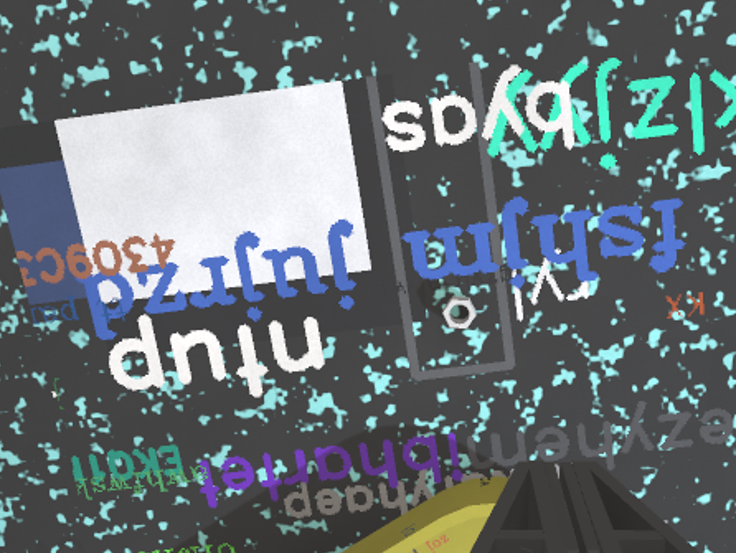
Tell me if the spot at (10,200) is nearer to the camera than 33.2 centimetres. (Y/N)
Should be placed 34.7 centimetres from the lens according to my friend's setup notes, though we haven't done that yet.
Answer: Y
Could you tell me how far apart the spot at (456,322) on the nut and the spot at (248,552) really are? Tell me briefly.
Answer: ~11.8 centimetres
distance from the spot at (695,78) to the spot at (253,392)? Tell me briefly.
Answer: Roughly 18 centimetres.
